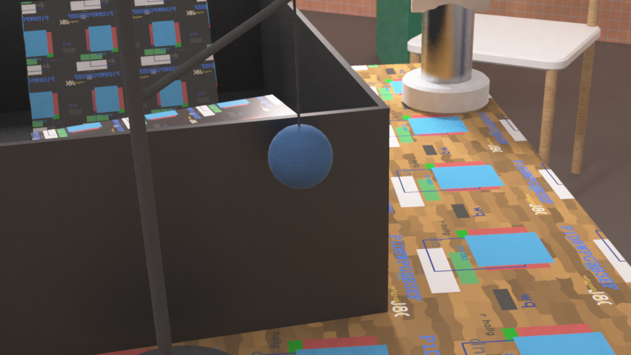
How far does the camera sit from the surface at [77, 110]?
0.92 m
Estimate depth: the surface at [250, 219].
0.59 m
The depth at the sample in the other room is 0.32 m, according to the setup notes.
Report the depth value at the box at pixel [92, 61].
0.93 m
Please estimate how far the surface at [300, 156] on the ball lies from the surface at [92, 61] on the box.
0.49 m
